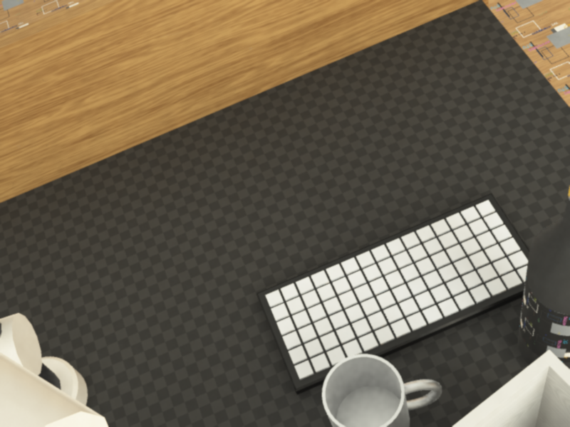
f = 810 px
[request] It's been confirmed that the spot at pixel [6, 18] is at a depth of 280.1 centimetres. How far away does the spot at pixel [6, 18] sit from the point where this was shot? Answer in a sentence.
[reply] The spot at pixel [6, 18] sits 280.1 centimetres from the camera.
